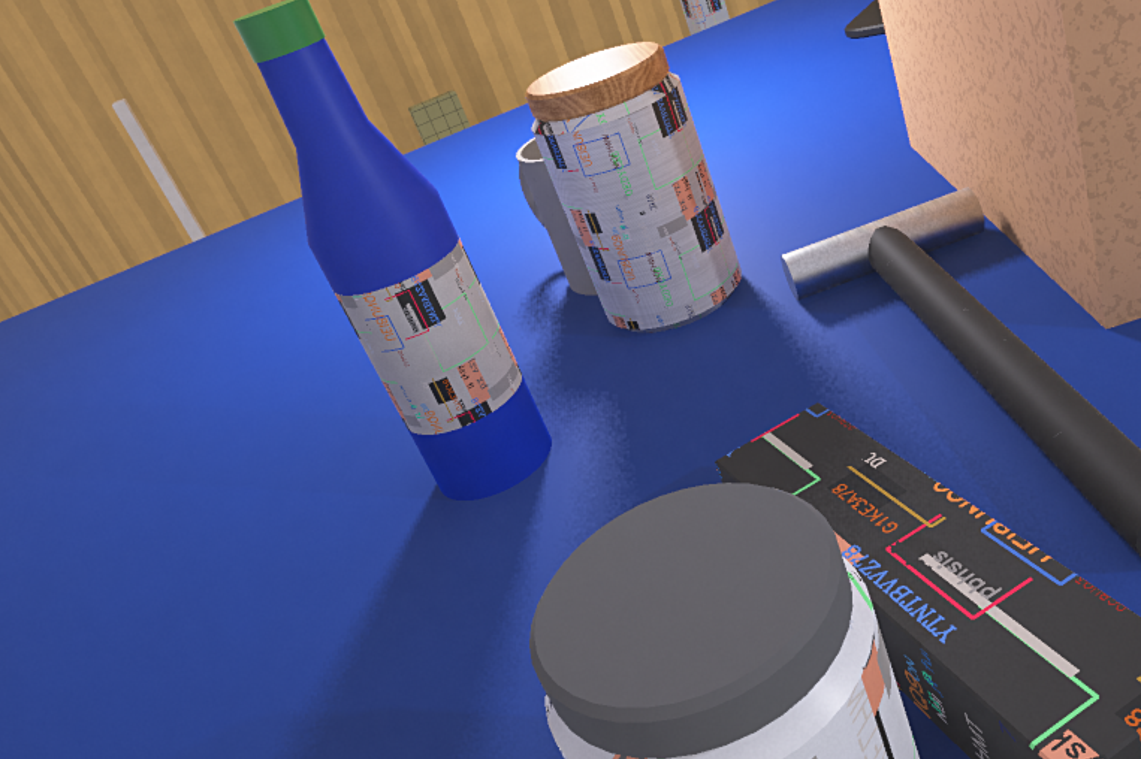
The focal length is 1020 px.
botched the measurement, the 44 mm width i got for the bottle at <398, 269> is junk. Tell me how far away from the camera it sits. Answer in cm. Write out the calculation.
Real span ≈ 5.8 cm
Endpoints: (325, 276), (450, 218)
Apparent span = √((450 - 325)² + (276 - 218)²) = 138 px
Distance = focal length × real span / apparent span = 1020 × 5.8 / 138 = 42.9 cm
